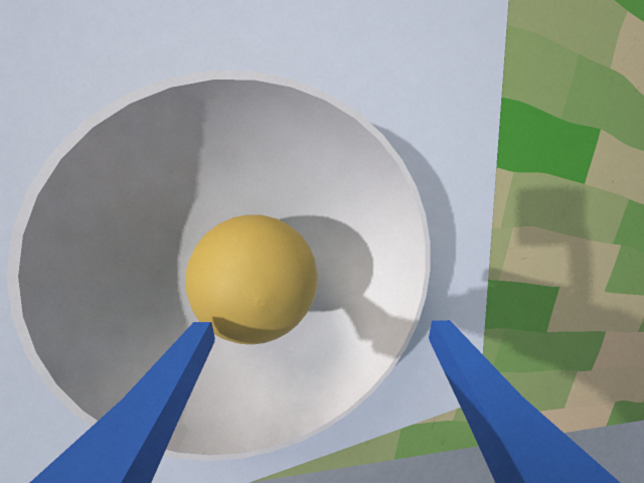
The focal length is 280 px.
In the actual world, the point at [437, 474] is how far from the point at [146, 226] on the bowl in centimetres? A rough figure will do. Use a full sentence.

Measured in 3D, the distance from the point at [146, 226] on the bowl to the point at [437, 474] is 223 centimeters.

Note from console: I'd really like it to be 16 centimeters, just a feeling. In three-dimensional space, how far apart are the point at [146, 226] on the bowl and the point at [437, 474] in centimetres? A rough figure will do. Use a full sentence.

The segment joining the point at [146, 226] on the bowl and the point at [437, 474] has a length of 223 centimeters.

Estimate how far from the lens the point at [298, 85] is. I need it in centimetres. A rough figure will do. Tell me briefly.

The depth of the point at [298, 85] is 11 centimeters.

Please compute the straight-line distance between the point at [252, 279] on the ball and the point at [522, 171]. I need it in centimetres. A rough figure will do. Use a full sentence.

The segment joining the point at [252, 279] on the ball and the point at [522, 171] has a length of 21 centimeters.

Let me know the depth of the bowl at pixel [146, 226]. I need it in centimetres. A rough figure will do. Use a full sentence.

The z-distance from the camera to the bowl at pixel [146, 226] is 13 centimeters.

